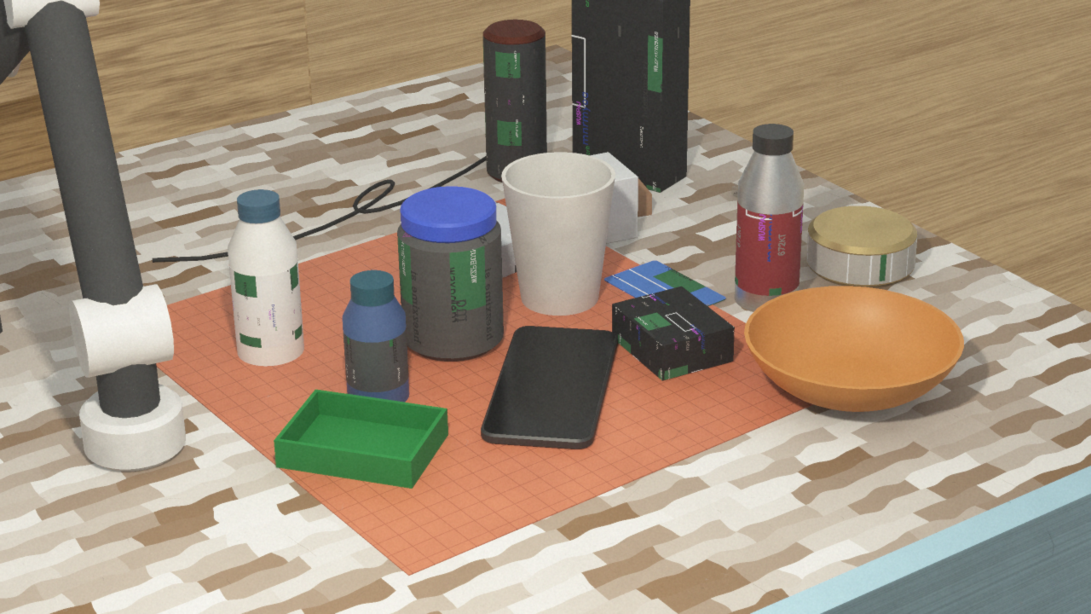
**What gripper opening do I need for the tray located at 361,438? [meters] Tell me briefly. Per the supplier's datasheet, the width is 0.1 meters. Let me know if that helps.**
0.1 meters

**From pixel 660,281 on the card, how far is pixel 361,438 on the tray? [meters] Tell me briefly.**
0.3 meters

